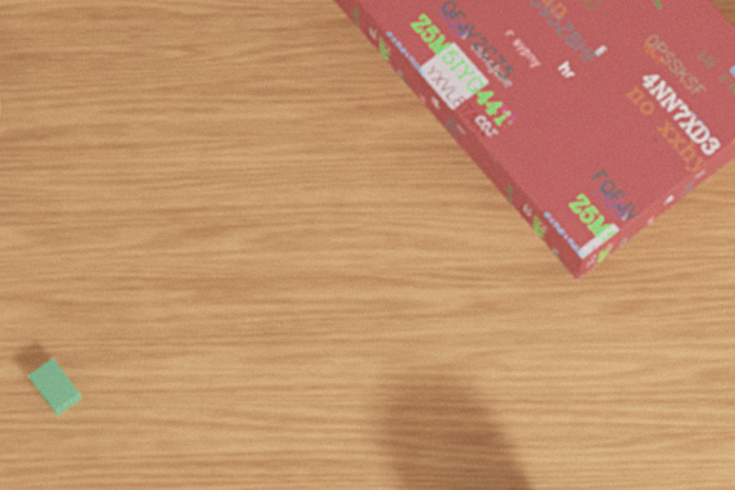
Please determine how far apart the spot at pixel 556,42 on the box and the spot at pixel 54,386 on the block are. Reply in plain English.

Taking depth into account, the spot at pixel 556,42 on the box and the spot at pixel 54,386 on the block are 1.5 ft apart.

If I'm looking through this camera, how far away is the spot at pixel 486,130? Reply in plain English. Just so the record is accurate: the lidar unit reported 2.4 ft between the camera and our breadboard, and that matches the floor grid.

Along the camera's viewing axis, the spot at pixel 486,130 is 6.3 ft out.

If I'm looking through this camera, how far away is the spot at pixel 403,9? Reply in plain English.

The distance between the lens and the spot at pixel 403,9 is 6.4 ft.

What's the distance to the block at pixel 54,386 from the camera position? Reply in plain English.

Seen from the camera, the block at pixel 54,386 lies at a depth of 6.2 ft.

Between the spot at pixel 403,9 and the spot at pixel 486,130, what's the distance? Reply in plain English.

The Euclidean distance from the spot at pixel 403,9 to the spot at pixel 486,130 measures 0.4 ft.

